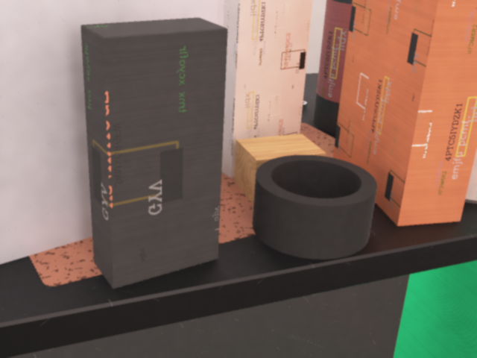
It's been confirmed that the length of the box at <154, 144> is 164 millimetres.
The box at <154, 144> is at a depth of 374 millimetres.
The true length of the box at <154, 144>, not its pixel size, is 164 millimetres.
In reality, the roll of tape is 87 millimetres wide.
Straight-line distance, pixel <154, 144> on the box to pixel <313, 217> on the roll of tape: 127 millimetres.
